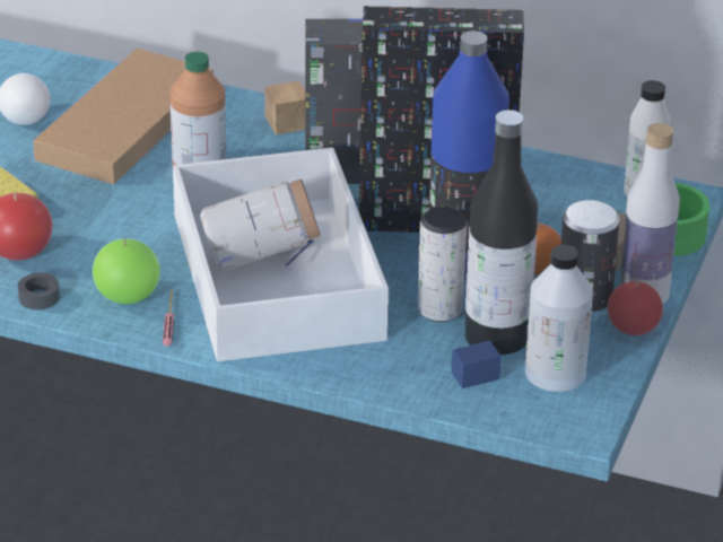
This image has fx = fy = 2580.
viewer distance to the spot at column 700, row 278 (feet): 11.7
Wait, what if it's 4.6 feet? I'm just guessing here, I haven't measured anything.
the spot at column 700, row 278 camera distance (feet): 11.7
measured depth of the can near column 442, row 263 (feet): 9.8
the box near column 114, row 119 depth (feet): 10.9
